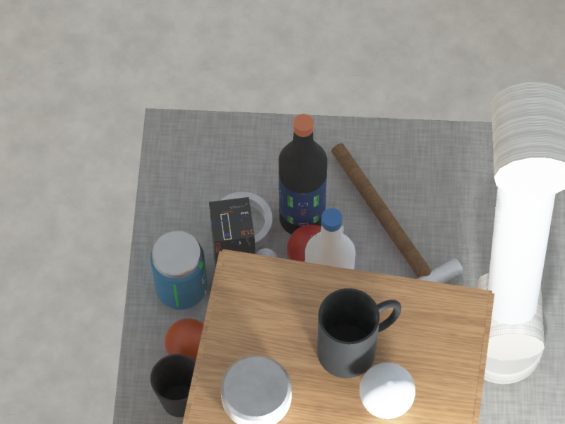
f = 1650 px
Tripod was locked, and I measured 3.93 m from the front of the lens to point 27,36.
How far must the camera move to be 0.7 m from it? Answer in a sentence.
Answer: That comes to 3.23 m.
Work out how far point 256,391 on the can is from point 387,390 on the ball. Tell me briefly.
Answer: Straight line: 0.16 m.
